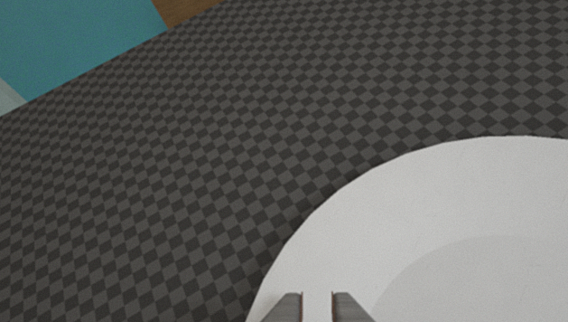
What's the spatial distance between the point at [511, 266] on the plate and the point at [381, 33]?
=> 216 mm
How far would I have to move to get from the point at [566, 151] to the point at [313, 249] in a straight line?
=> 142 mm
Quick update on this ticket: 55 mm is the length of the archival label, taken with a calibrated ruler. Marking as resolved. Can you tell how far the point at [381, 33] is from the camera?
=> 332 mm
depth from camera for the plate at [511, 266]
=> 186 mm
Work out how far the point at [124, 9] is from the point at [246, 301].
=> 2327 mm
